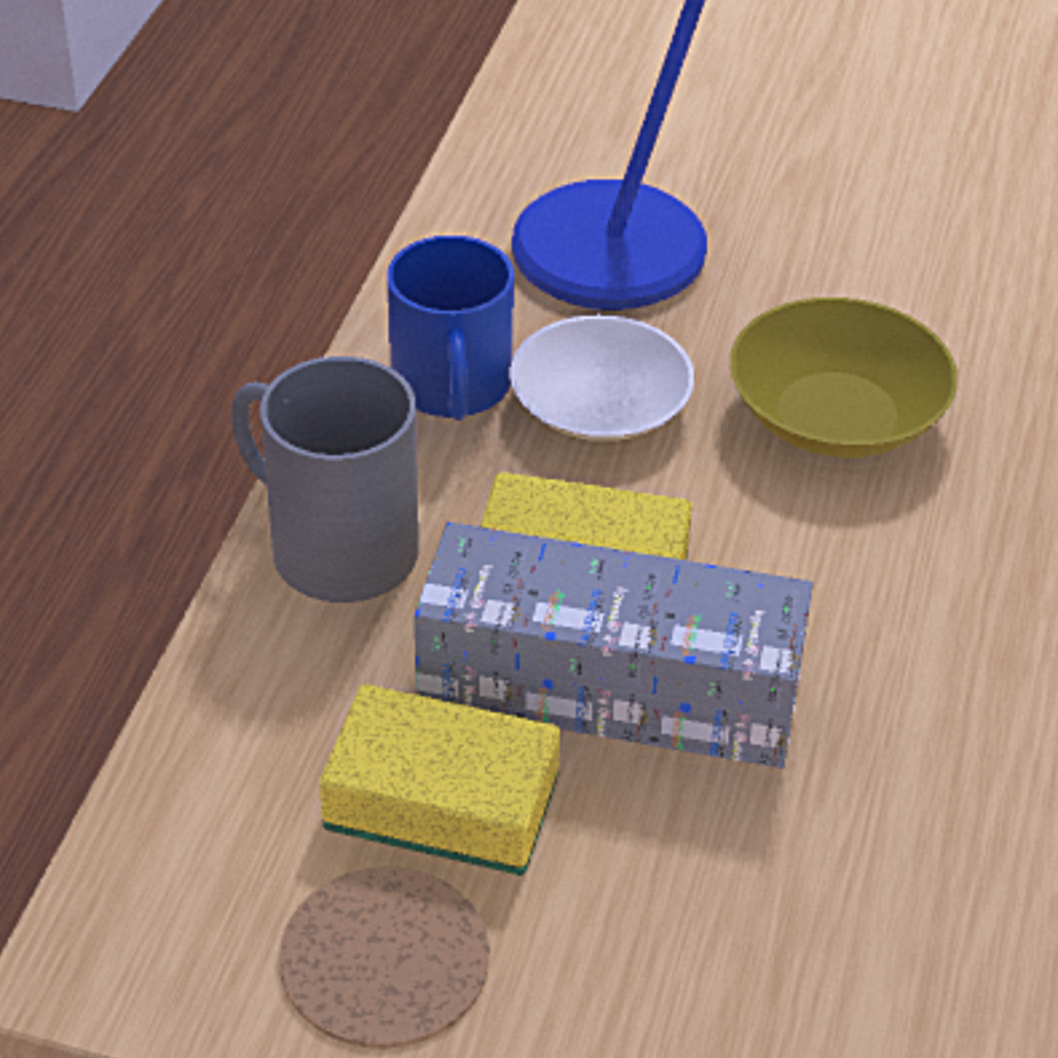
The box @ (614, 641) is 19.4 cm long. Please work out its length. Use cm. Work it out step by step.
Actual size ≈ 19.4 cm (given)
Answer: 19.4 cm
